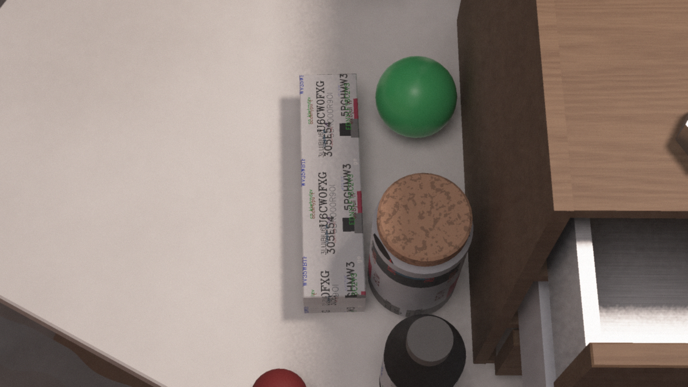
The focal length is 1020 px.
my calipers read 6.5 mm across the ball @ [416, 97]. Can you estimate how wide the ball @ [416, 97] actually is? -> 6.5 mm can't be right. It looks like about 6.5 cm.
